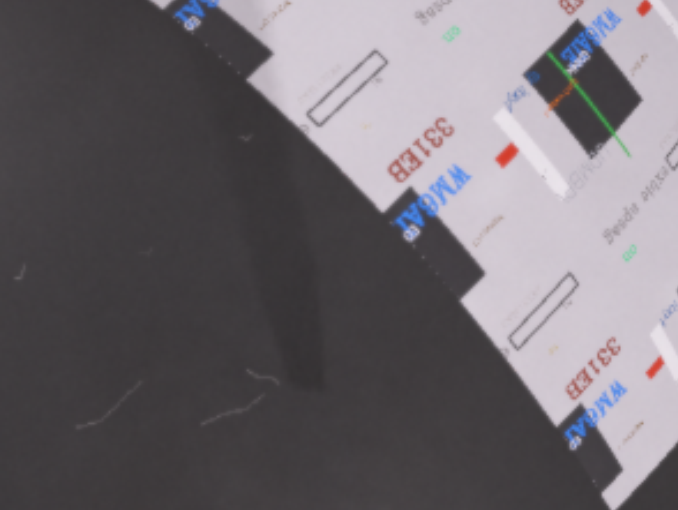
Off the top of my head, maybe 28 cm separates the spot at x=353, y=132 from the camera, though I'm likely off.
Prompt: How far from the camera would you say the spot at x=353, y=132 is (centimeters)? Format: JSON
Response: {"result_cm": 15.6}

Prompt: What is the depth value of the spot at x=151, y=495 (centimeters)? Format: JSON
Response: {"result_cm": 14.8}

